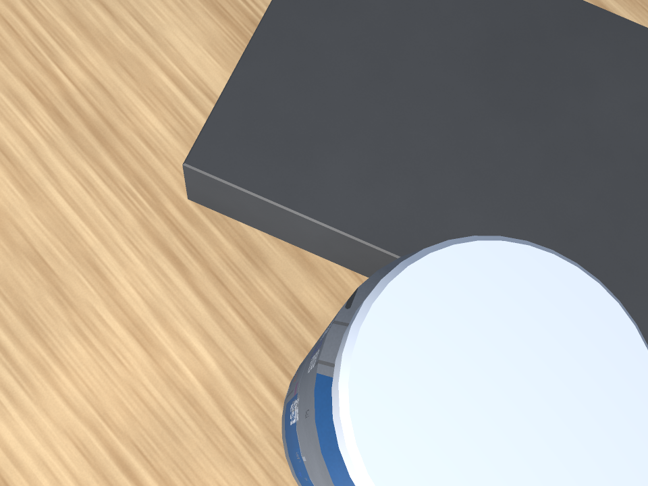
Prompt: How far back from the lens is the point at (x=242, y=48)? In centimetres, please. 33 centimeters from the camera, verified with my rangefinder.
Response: 33 cm

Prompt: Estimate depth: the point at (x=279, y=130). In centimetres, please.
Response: 27.6 cm

